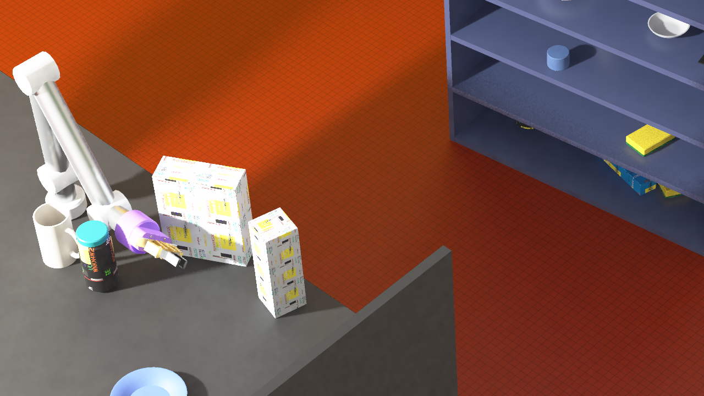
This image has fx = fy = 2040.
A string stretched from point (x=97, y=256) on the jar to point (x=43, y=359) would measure 0.2 meters.
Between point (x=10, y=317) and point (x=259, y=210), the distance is 1.5 meters.
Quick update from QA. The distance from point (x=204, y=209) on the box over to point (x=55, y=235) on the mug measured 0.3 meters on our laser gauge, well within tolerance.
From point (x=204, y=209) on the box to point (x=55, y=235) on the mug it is 0.3 meters.
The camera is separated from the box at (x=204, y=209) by 3.9 meters.
